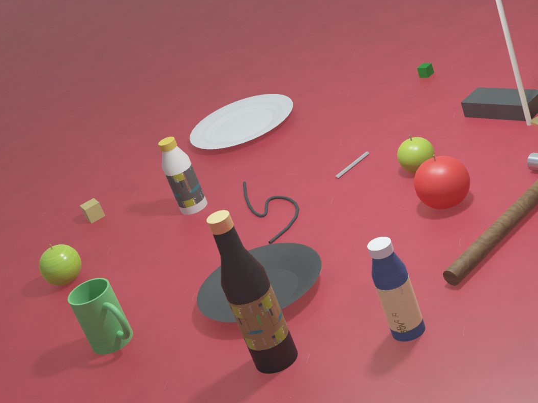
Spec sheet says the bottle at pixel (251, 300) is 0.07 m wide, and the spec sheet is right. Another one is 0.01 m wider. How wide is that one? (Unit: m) 0.08 m
